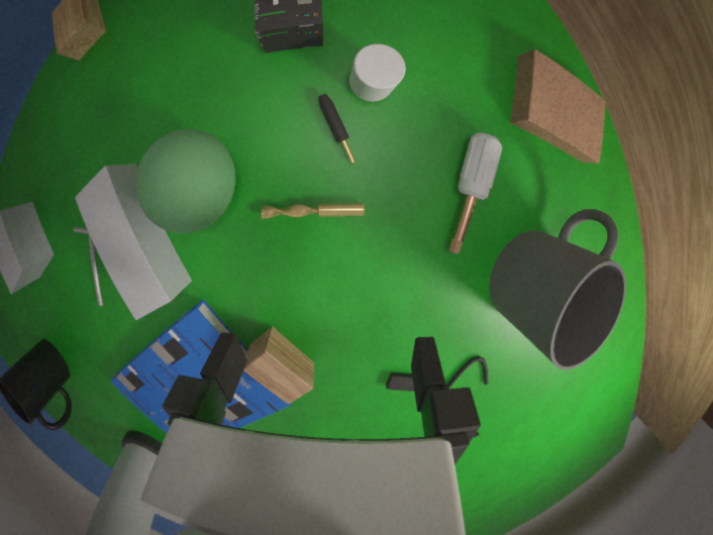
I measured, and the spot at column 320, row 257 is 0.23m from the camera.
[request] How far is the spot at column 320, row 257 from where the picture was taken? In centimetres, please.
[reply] 23 centimeters
